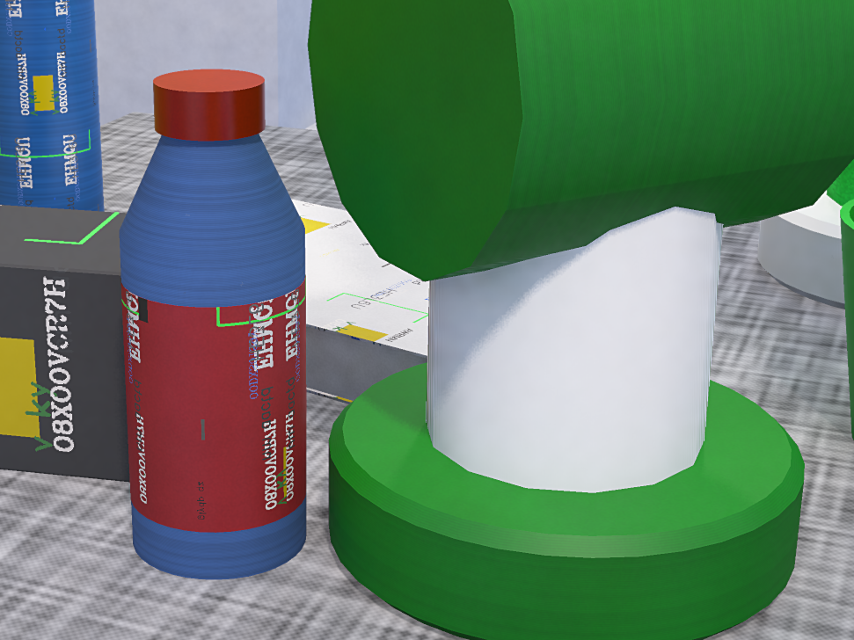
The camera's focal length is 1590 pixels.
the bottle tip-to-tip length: 14 centimeters
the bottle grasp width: 5 centimeters
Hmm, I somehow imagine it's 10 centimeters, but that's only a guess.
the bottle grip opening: 5 centimeters
